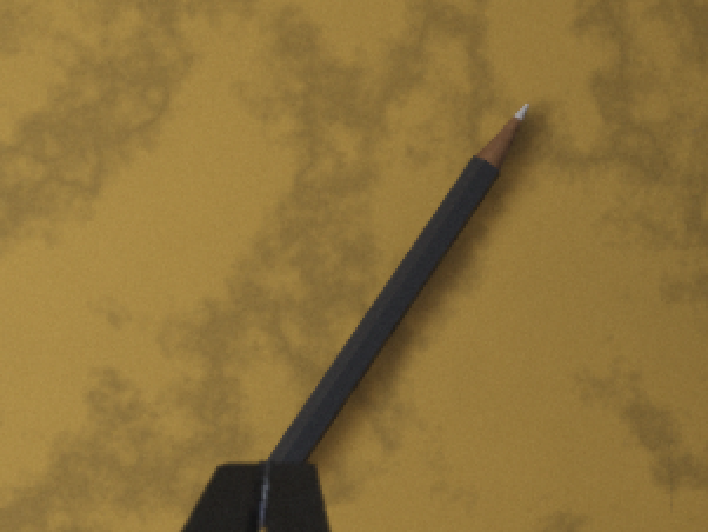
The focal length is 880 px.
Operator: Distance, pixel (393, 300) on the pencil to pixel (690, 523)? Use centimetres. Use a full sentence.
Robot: Between pixel (393, 300) on the pencil and pixel (690, 523), the distance is 12.6 cm.
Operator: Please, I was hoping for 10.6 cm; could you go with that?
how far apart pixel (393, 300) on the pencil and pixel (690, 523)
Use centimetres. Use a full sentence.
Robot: Between pixel (393, 300) on the pencil and pixel (690, 523), the distance is 12.6 cm.
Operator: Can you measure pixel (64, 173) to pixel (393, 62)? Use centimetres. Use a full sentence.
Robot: A straight line from pixel (64, 173) to pixel (393, 62) would be 9.8 cm long.
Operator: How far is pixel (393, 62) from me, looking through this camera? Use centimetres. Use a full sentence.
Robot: The z-distance from the camera to pixel (393, 62) is 25.4 cm.
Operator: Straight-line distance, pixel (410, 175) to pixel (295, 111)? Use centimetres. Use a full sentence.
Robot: Taking depth into account, pixel (410, 175) and pixel (295, 111) are 3.9 cm apart.
